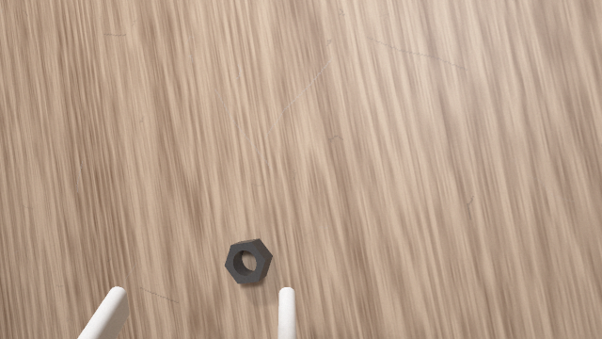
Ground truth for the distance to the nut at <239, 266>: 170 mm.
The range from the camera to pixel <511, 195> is 143 mm.
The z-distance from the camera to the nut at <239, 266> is 170 mm.
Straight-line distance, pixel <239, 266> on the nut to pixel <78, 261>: 93 mm.
